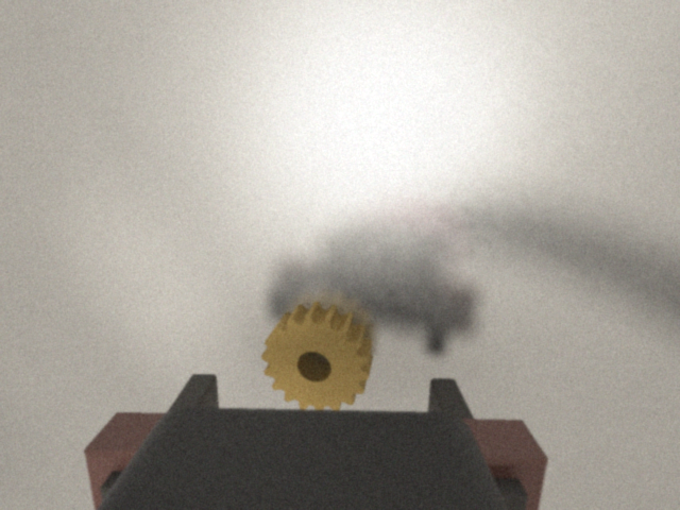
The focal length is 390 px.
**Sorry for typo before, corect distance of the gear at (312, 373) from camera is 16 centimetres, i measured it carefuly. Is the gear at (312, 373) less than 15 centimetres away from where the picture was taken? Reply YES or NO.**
NO

